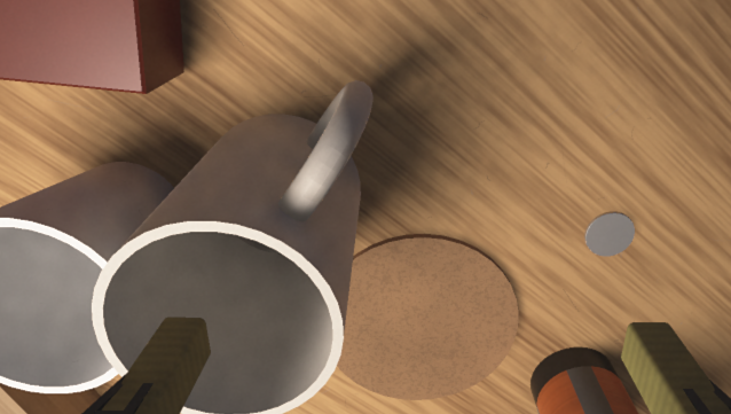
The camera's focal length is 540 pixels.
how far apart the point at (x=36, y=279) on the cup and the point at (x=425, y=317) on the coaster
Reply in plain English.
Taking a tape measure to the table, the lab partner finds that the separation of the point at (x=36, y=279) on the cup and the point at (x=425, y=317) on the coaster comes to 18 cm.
The straight-line distance between the point at (x=36, y=279) on the cup and the point at (x=425, y=317) on the coaster is 18 cm.
